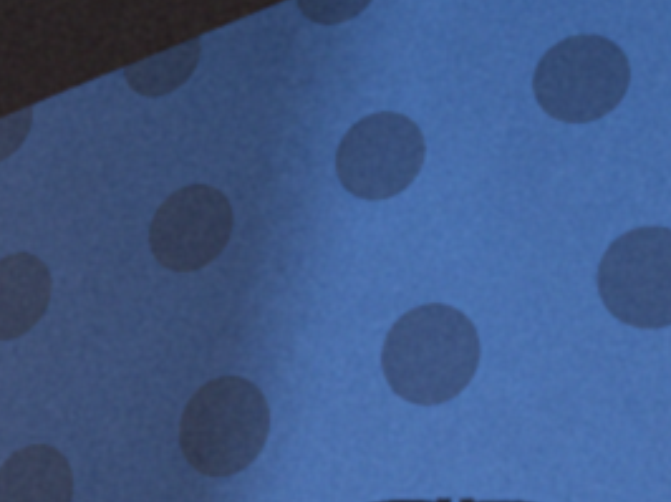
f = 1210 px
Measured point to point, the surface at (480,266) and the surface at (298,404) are 4 cm apart.
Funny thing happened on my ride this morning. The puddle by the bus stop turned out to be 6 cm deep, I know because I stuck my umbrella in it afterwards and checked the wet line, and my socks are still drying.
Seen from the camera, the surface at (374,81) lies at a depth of 22 cm.
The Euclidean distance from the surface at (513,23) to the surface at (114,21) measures 53 cm.
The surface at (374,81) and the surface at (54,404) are 8 cm apart.
